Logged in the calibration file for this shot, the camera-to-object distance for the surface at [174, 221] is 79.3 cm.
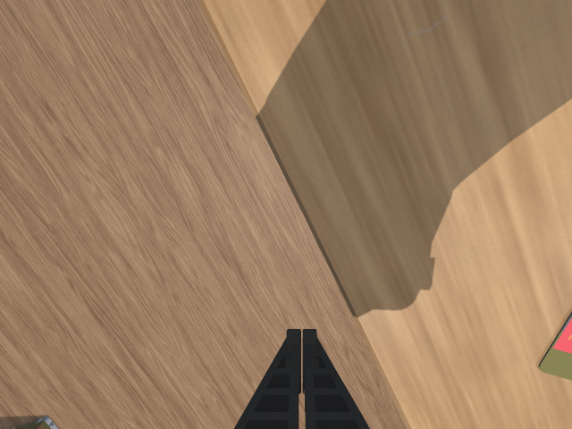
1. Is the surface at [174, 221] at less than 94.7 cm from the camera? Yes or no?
Yes.
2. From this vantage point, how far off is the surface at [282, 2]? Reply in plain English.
That's 9.8 cm.
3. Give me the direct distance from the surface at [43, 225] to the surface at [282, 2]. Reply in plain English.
87.3 cm
